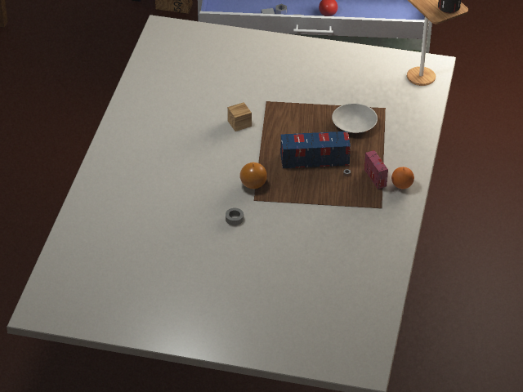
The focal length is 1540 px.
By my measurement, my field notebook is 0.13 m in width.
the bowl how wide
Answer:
Roughly 0.14 m.
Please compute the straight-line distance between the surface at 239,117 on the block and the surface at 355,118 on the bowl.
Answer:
Roughly 0.36 m.
